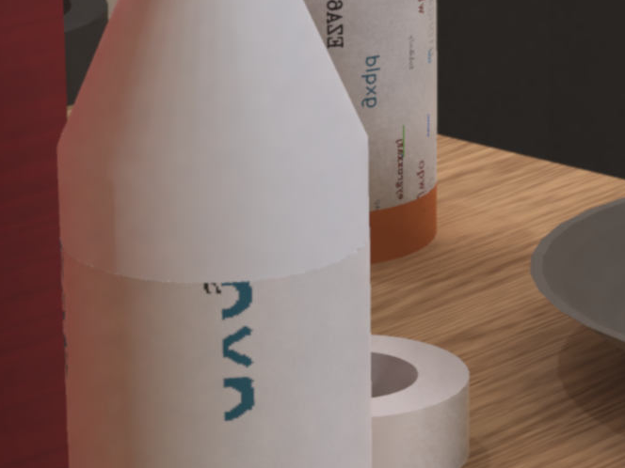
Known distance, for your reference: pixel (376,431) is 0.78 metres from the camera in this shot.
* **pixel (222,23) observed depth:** 0.61 metres.
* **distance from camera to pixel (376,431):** 0.78 metres.
